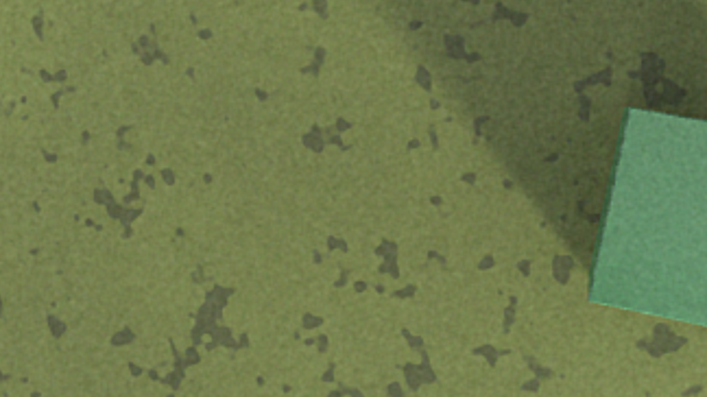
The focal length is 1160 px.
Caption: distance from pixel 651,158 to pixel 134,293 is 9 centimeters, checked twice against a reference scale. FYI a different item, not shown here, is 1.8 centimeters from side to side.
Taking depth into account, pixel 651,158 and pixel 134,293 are 9 centimeters apart.
